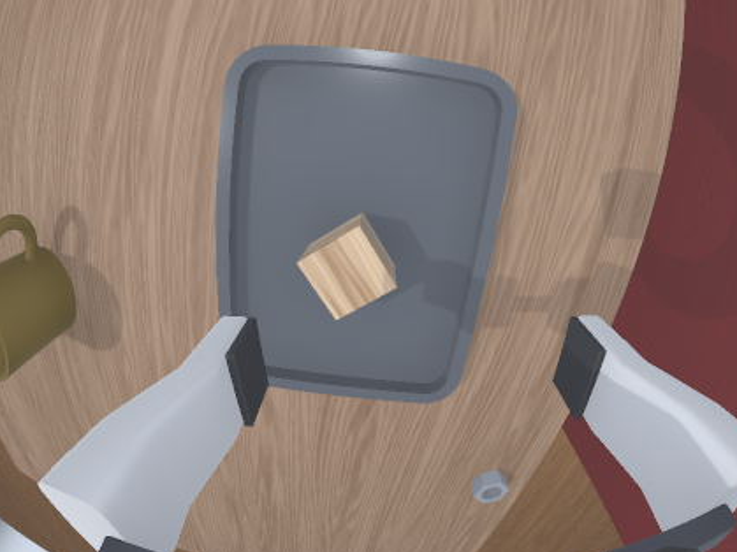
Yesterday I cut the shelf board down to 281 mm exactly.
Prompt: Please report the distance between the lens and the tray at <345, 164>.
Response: 177 mm

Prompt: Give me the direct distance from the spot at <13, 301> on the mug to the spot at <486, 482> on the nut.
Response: 354 mm

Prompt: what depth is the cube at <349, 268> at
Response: 162 mm

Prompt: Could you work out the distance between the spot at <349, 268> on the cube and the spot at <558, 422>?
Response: 202 mm

